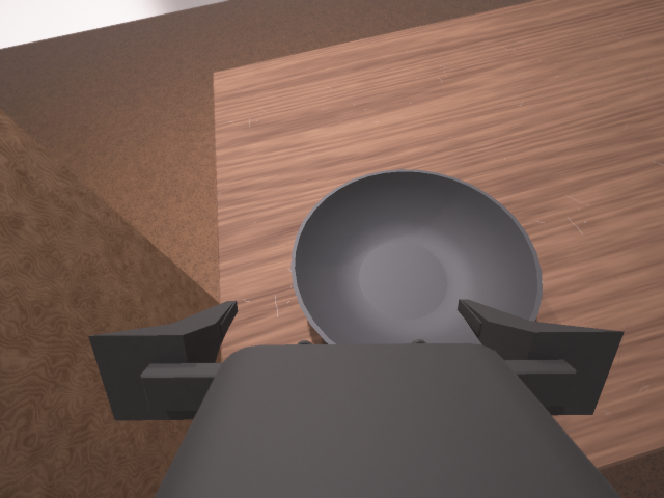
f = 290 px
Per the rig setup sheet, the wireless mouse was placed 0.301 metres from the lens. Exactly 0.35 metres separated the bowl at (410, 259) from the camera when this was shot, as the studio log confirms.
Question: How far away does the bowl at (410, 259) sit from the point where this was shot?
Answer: The distance from the camera to the bowl at (410, 259) is 0.35 metres.

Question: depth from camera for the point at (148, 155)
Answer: The point at (148, 155) sits 2.66 metres from the camera.

